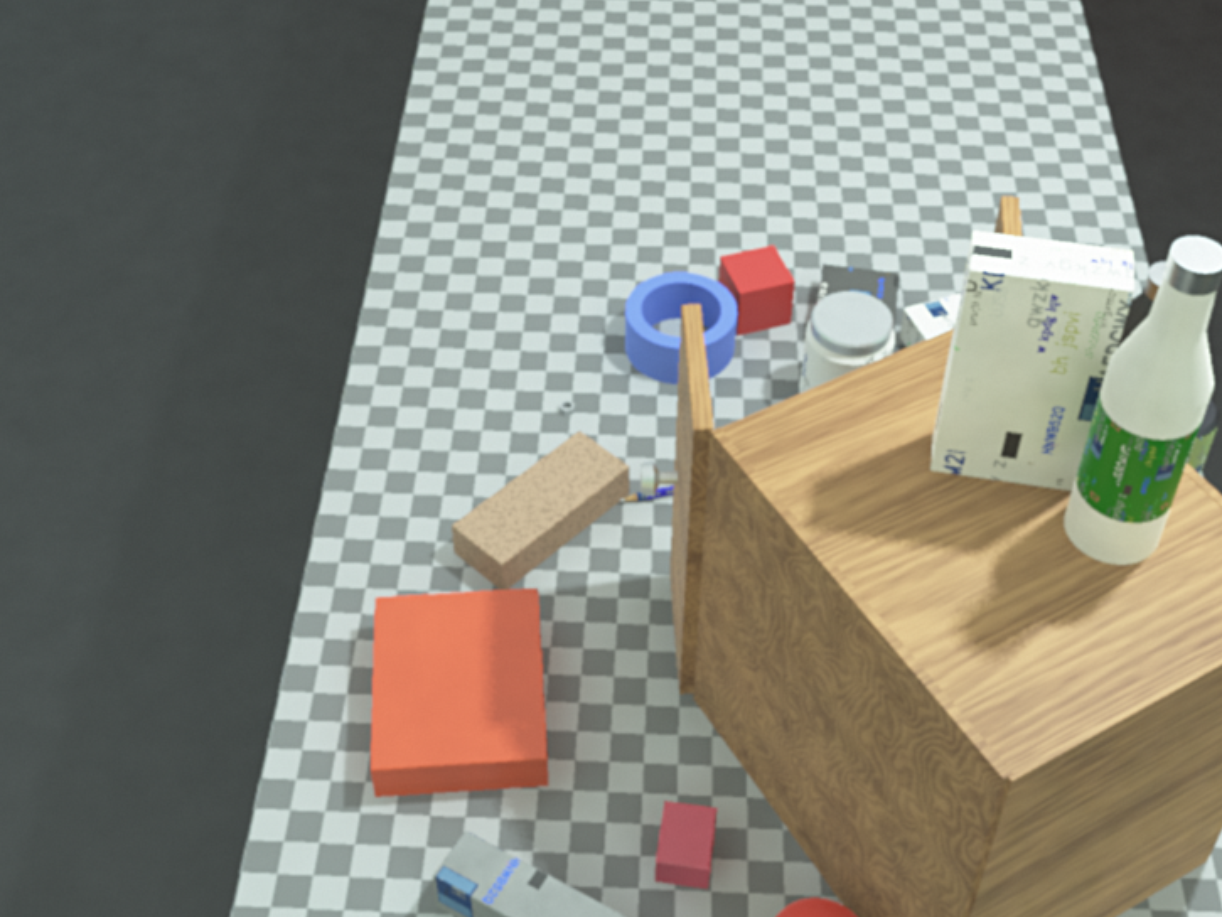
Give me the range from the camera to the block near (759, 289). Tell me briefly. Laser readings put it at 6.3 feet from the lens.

The camera sees the block near (759, 289) at a depth of 6.3 feet.

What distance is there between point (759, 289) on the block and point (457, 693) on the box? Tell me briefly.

Between point (759, 289) on the block and point (457, 693) on the box, the distance is 2 feet.

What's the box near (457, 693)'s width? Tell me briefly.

The physical width of the box near (457, 693) comes out to 0.5 feet.

